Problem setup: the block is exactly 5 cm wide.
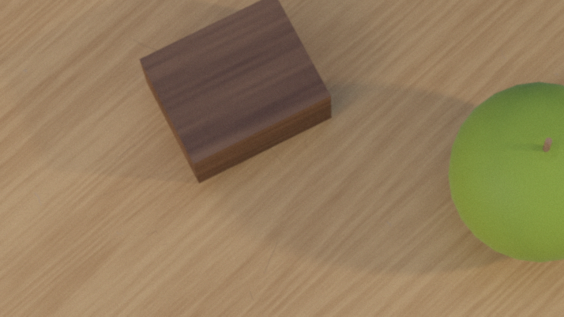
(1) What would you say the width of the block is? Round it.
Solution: 5 cm
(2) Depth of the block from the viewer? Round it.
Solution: 65 cm
